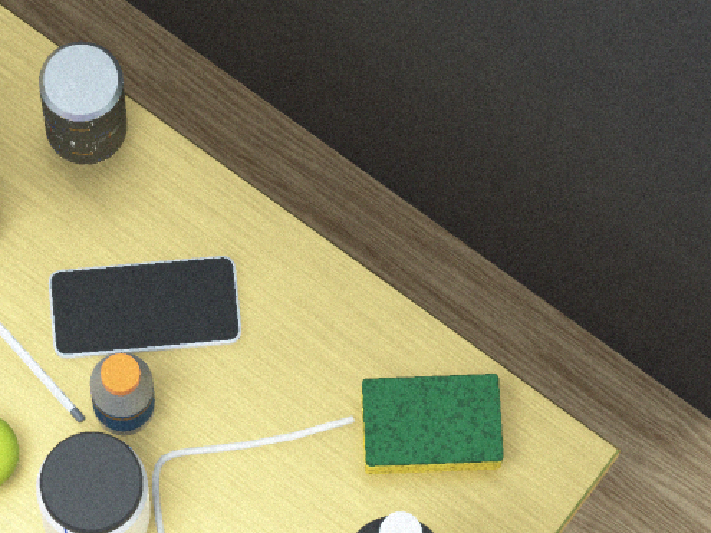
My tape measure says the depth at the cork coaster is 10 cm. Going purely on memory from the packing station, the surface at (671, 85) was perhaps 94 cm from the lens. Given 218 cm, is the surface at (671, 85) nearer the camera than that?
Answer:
No
